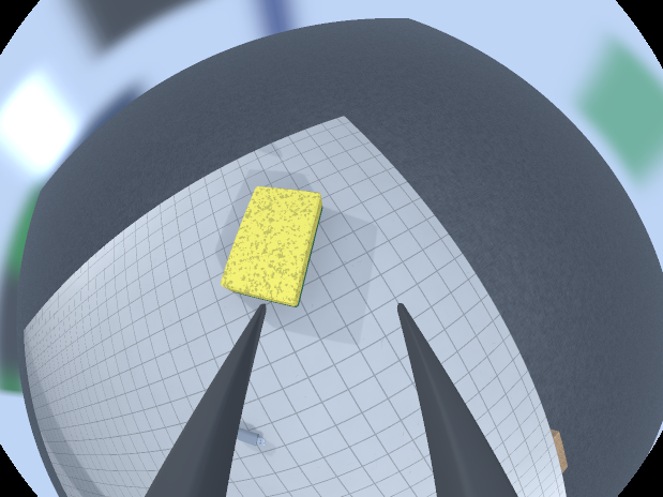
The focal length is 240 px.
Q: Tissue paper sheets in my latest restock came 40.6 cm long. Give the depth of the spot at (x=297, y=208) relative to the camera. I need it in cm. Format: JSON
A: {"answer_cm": 22.5}
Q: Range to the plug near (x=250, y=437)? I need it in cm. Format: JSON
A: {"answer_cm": 15.9}
